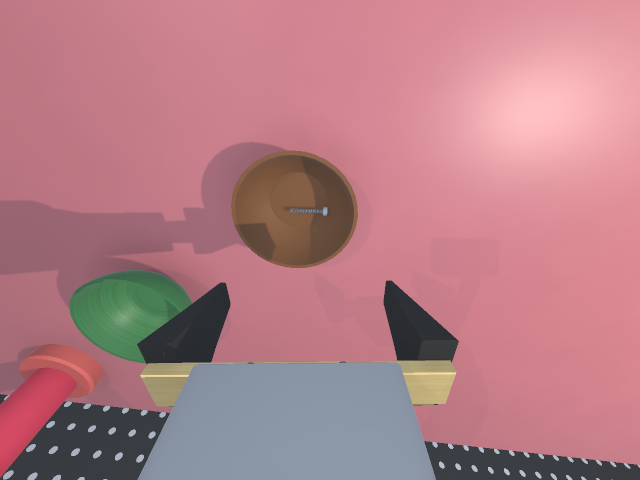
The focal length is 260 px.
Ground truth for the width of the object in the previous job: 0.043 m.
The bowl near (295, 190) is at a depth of 0.227 m.
